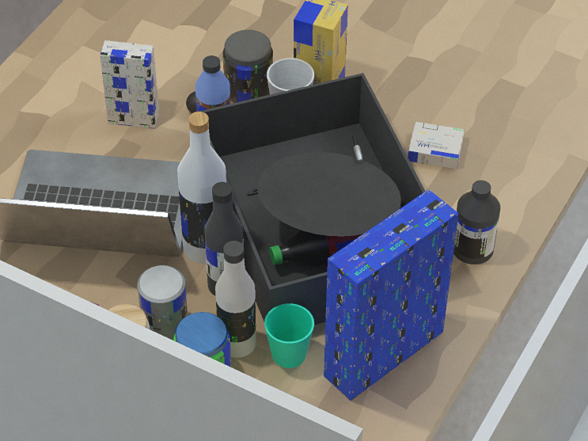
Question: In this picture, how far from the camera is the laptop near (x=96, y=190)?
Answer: The camera is 2.68 meters from the laptop near (x=96, y=190).

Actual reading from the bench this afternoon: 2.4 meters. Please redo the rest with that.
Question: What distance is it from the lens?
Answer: That's 2.4 meters.

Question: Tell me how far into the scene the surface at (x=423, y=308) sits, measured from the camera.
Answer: That's 2.15 meters.

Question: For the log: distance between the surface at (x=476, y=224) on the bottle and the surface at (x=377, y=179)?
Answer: It comes to 0.17 meters.

